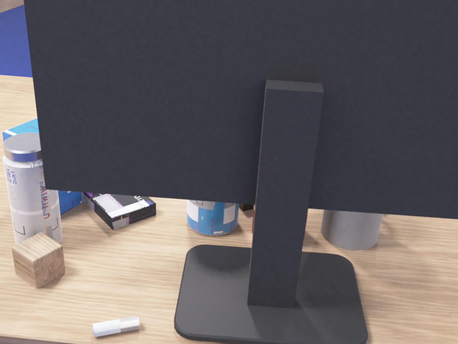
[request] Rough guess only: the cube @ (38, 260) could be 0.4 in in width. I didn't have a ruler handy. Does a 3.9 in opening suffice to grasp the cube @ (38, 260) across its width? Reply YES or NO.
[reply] YES
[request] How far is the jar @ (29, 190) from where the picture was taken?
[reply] Somewhere near 28.2 in.
